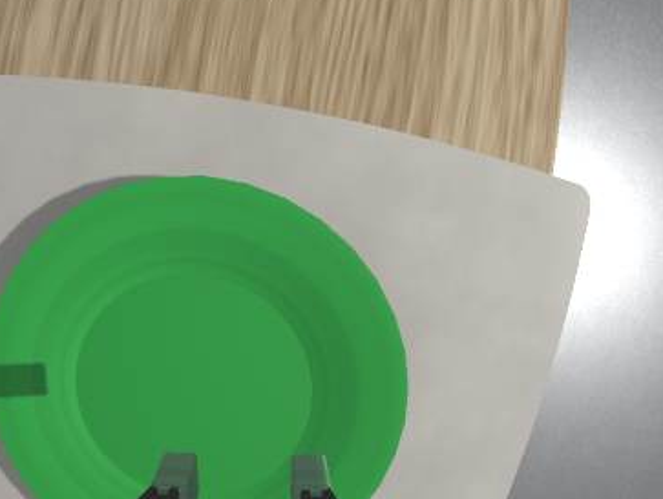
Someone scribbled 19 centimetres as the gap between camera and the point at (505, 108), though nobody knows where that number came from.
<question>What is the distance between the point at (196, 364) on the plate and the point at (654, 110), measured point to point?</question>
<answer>116.2 centimetres.</answer>
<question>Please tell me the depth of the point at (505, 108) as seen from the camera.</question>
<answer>24.8 centimetres.</answer>
